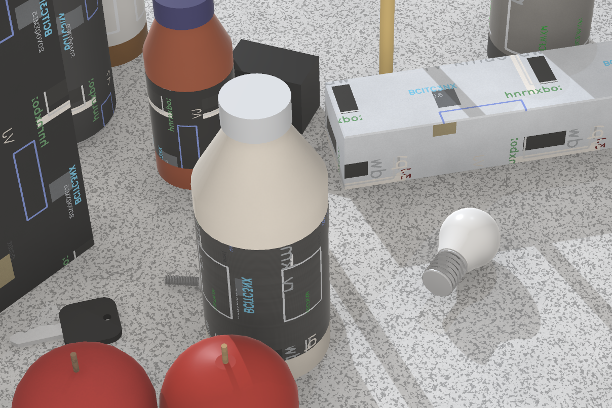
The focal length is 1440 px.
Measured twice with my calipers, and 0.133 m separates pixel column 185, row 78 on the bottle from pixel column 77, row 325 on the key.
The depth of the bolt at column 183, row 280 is 0.714 m.
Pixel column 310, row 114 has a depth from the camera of 0.807 m.
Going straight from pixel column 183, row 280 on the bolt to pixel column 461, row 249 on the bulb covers 0.138 m.
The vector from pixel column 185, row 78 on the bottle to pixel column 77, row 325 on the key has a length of 0.133 m.
